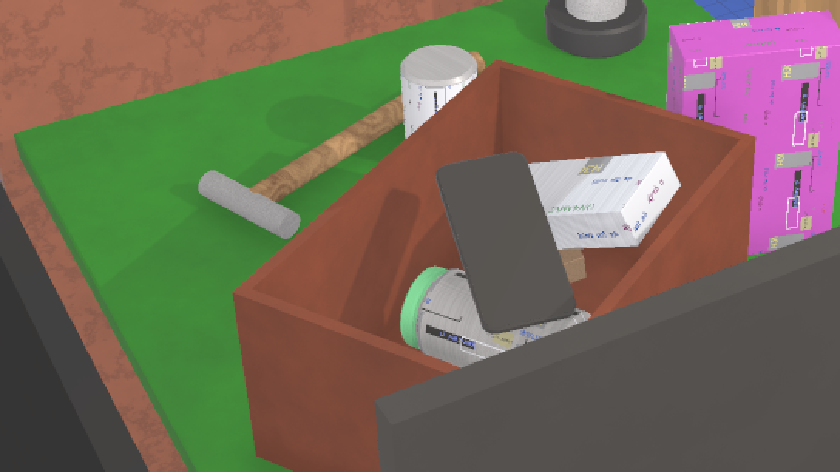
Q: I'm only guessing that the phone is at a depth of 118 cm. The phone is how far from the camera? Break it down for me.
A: Physical span ~ 7.7 cm
Edges: (459, 256), (549, 227)
Apparent span = sqrt((549 - 459)**2 + (256 - 227)**2) = 95 px
Focal length ~ 1760 px
Depth = focal length * physical span / apparent span = 1760 * 7.7 / 95 = 142.7 cm
